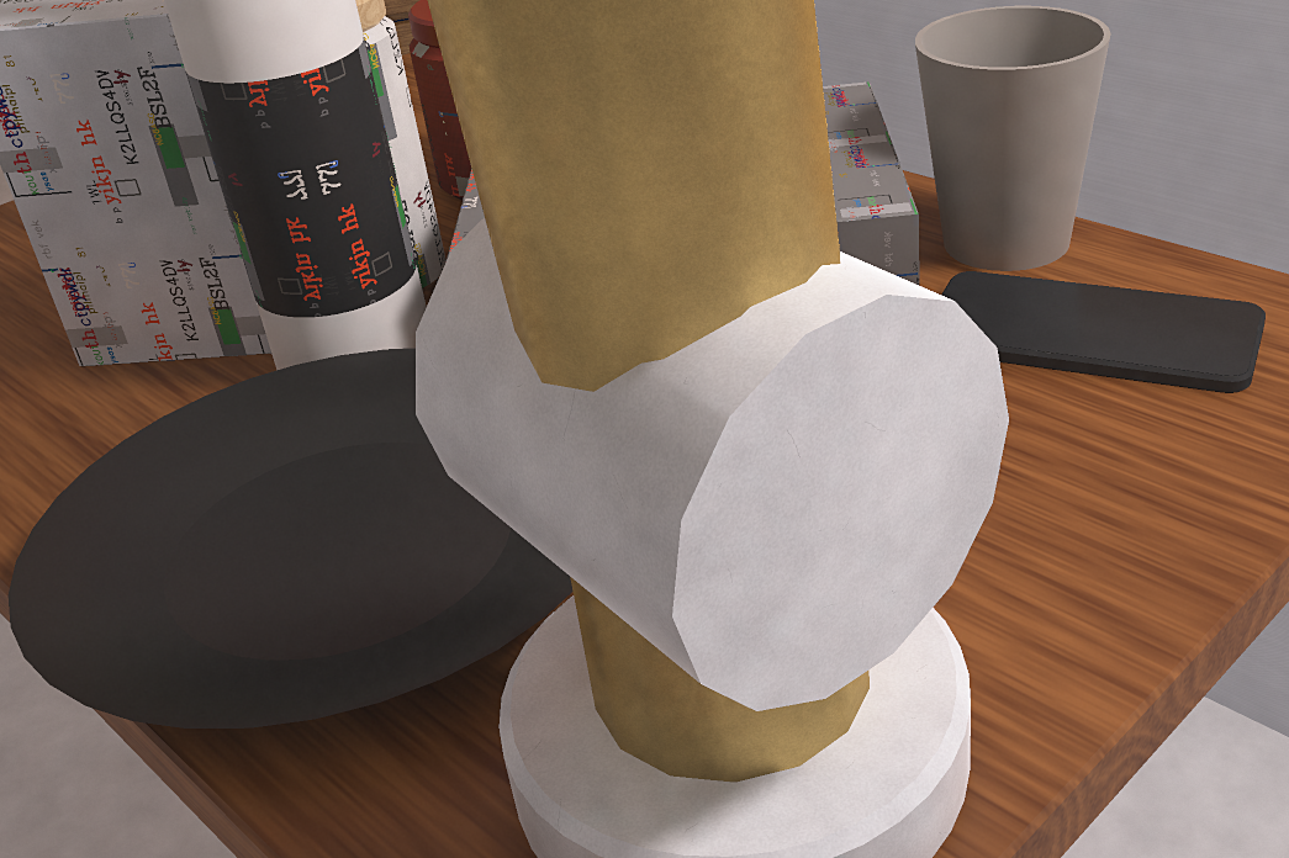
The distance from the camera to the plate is 54.5 cm.
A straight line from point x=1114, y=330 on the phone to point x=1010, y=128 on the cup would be 10.4 cm long.
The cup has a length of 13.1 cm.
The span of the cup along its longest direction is 13.1 cm.
